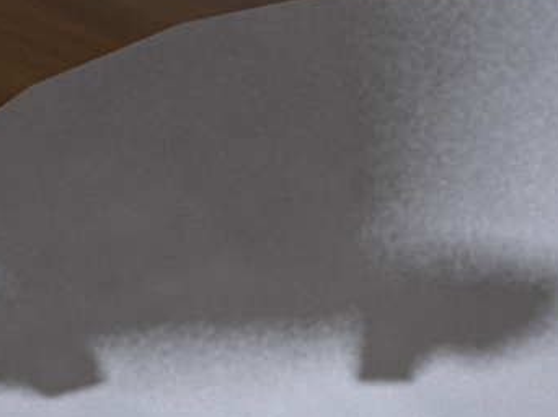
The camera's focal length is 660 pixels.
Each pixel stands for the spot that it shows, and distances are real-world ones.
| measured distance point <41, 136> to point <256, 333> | 2.2 in. |
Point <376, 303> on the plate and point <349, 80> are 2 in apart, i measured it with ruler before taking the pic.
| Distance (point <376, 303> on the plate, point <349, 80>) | 2 in. |
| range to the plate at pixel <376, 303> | 4.8 in. |
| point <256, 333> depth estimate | 5 in. |
